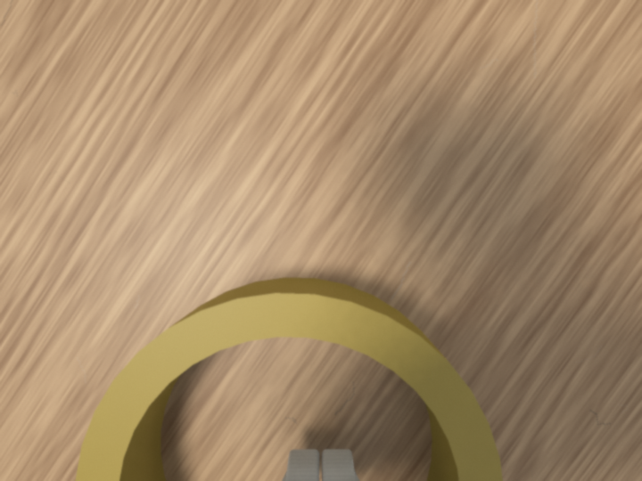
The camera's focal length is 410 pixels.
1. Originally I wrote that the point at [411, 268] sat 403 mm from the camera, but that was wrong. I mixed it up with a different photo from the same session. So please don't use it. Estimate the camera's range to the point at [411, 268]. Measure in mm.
112 mm
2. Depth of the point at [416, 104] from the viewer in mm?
110 mm
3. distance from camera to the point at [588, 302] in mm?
112 mm
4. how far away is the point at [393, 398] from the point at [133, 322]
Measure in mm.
75 mm
